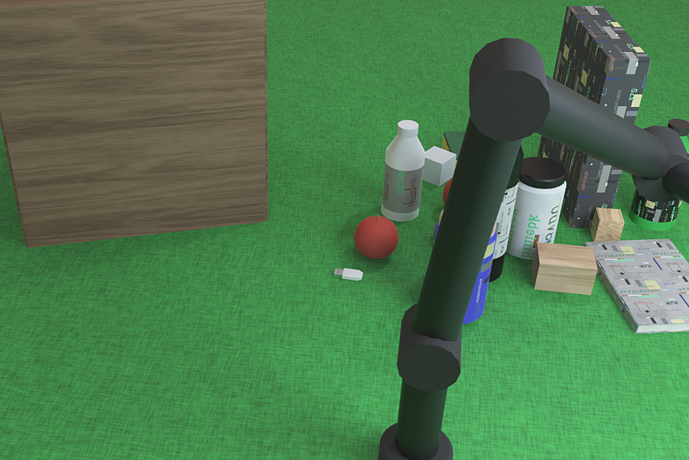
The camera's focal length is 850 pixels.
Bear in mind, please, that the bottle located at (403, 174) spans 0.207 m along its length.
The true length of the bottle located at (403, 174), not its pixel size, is 0.207 m.
